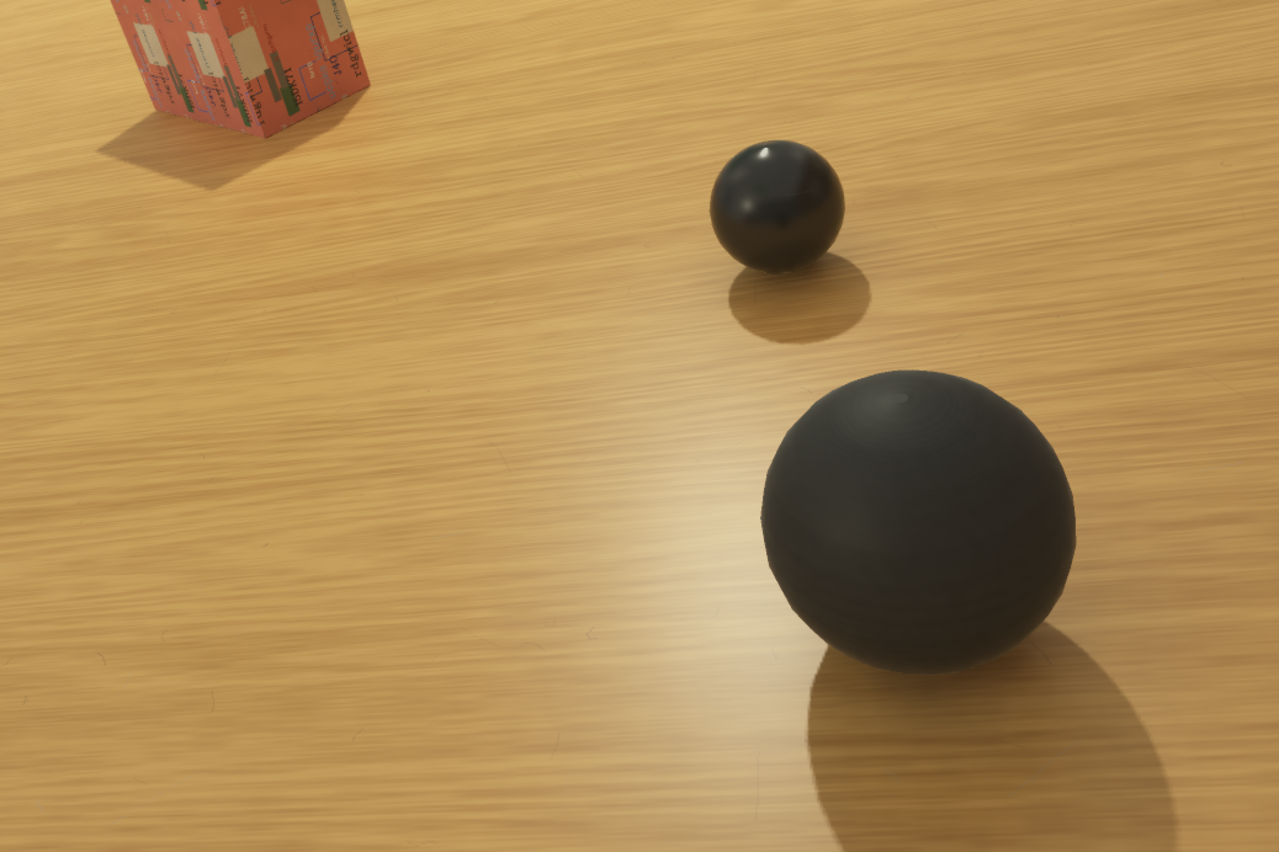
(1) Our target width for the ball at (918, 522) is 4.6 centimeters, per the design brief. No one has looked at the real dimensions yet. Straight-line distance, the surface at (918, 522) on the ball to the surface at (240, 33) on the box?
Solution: 45 centimeters
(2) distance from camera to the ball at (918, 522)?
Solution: 21.3 centimeters
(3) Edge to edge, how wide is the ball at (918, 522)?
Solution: 5.4 centimeters
